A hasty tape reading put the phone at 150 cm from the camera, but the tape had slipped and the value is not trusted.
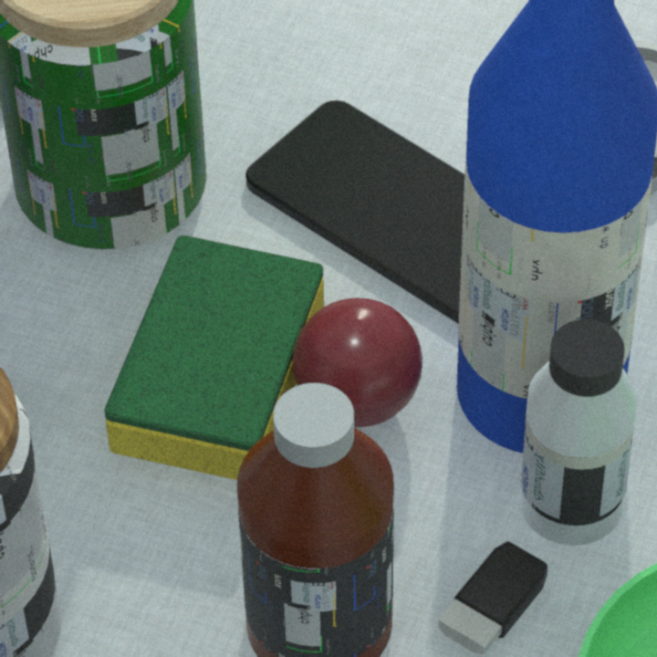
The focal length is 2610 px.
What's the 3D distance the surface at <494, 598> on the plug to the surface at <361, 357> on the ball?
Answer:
11.8 cm
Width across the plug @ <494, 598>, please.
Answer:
2.6 cm
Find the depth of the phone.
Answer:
122.9 cm
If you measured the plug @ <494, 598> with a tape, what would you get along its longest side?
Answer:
5 cm
